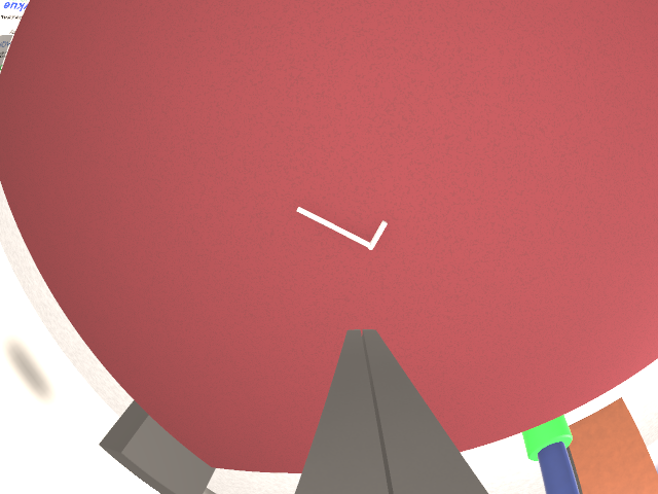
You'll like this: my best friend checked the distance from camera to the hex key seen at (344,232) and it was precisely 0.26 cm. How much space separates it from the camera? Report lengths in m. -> It looks closer to 0.263 m, so I'd double-check that 0.26 cm.
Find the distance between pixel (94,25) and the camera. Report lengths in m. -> About 0.217 m
